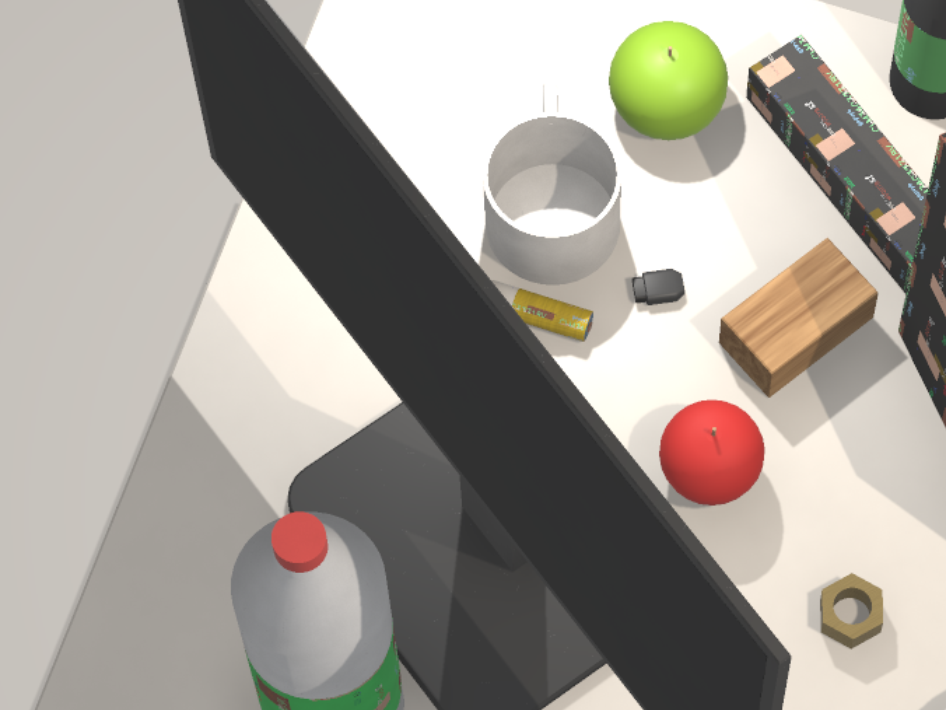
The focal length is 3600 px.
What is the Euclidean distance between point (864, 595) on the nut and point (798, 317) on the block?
Roughly 0.19 m in a straight line.
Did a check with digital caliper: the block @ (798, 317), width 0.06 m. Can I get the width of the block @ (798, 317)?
You said it's 0.06 m.
